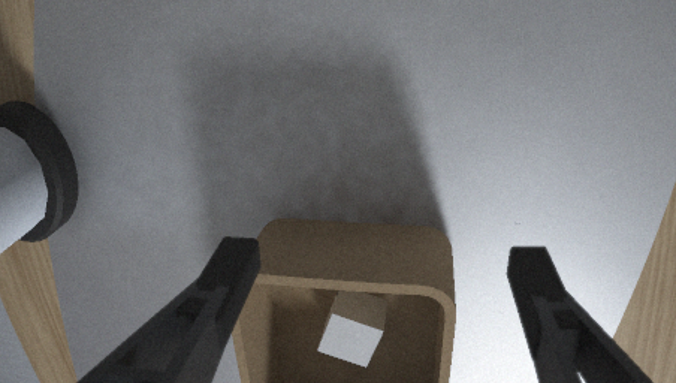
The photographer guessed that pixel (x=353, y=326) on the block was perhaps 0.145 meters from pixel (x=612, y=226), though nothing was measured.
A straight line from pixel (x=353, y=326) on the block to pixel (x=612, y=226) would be 0.15 meters long.
